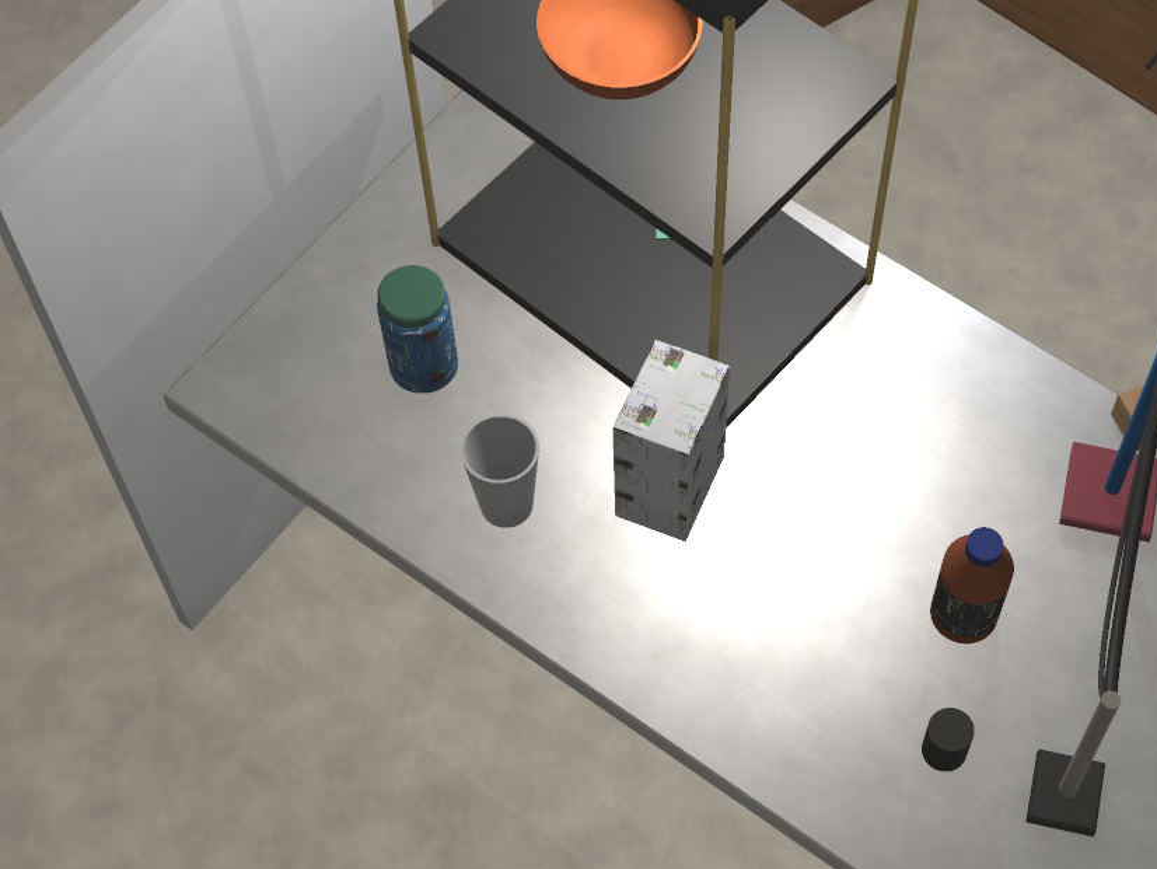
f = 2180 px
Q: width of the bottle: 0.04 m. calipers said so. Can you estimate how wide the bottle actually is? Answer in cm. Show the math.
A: Physical size ≈ 4.0 cm, as given
So the width is 4.0 cm.
